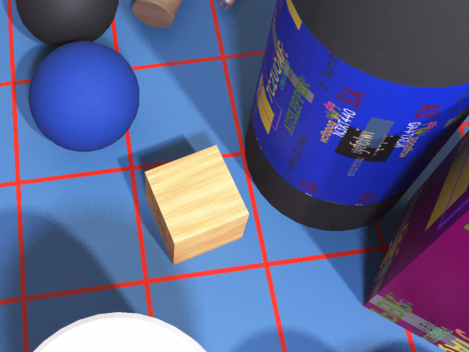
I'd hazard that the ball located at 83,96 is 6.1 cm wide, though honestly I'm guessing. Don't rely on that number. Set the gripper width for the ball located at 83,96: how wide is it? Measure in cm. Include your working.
Distance from the camera ≈ 37.1 cm
Edges: (29, 96), (139, 96)
Apparent size = 139 - 29 = 110 px
Focal length ≈ 750 px
Actual size = distance from the camera · apparent size / focal length = 37.1 · 110 / 750 = 5.4 cm
